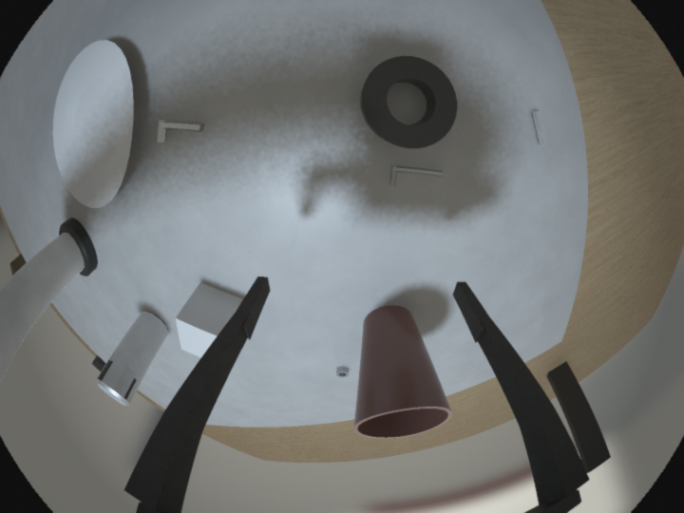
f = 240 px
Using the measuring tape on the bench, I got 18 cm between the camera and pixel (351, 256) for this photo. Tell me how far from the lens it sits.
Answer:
18 cm
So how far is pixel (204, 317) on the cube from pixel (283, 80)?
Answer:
18.4 cm
